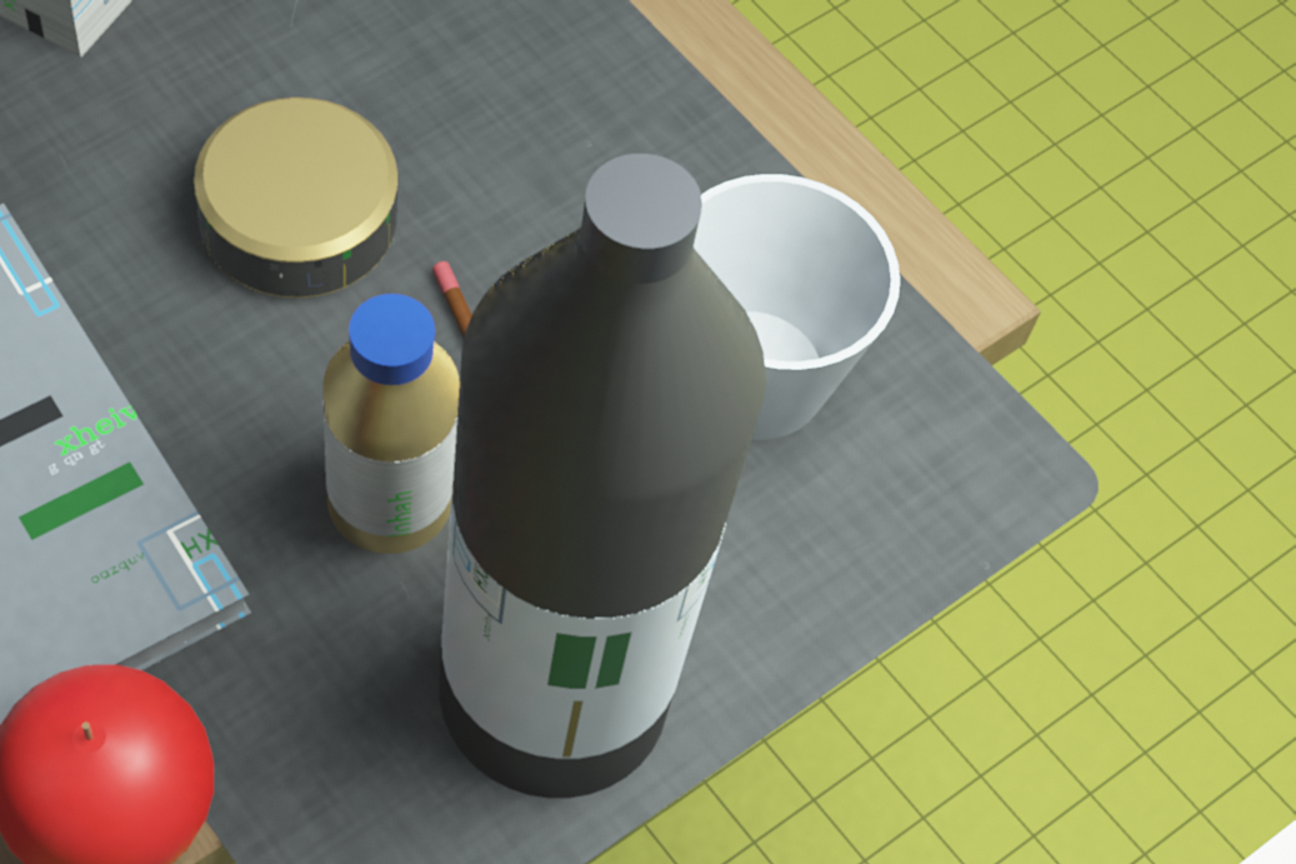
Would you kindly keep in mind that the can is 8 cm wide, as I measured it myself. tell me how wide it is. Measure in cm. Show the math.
Actual size ≈ 8.0 cm (from the question)
Answer: 8.0 cm
